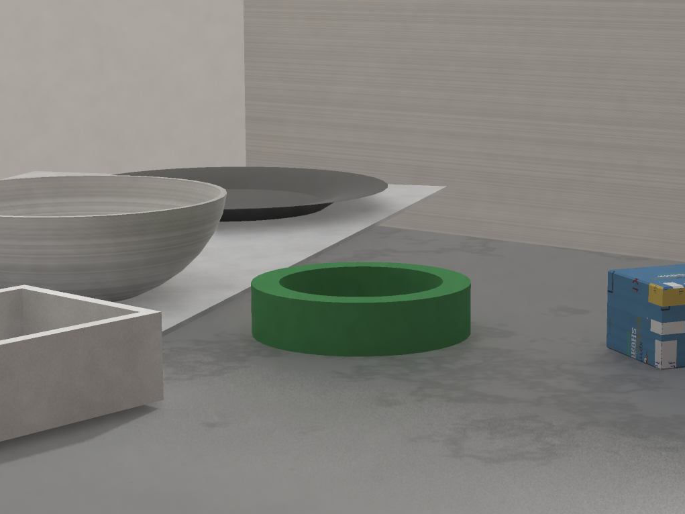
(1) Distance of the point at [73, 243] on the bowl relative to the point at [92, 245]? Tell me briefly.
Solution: Straight line: 0.9 centimetres.
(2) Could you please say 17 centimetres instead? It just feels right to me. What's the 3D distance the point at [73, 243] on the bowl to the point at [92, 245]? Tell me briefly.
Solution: 0.9 centimetres or so.
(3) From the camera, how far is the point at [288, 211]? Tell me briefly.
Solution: Somewhere near 113.2 centimetres.
